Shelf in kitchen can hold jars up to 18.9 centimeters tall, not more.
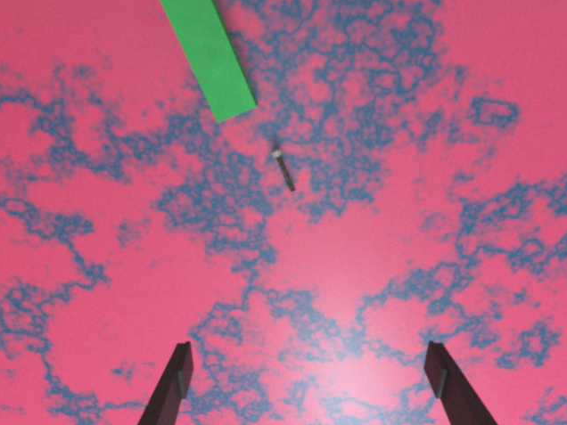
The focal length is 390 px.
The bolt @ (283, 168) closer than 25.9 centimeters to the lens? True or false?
False.
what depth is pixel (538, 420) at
48.9 centimeters.
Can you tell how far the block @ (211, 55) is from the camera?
29.9 centimeters.
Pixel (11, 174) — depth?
36.4 centimeters.
